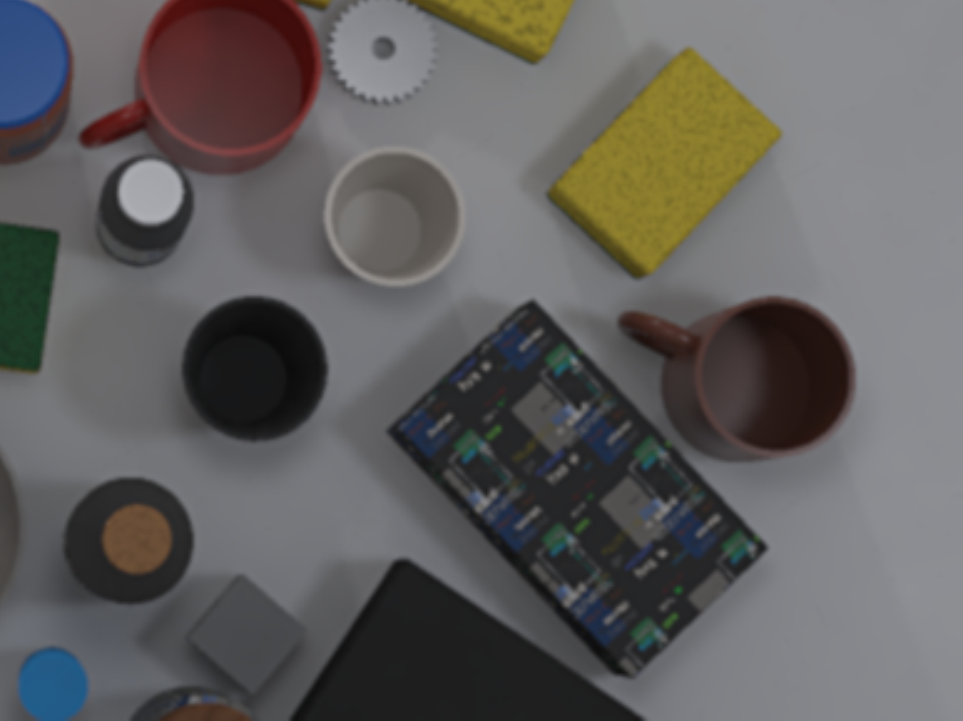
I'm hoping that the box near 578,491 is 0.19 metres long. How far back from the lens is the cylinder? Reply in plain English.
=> Roughly 1.62 metres.
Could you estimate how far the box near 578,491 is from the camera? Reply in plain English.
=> 1.67 metres.
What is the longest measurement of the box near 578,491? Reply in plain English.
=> Around 0.17 metres long.
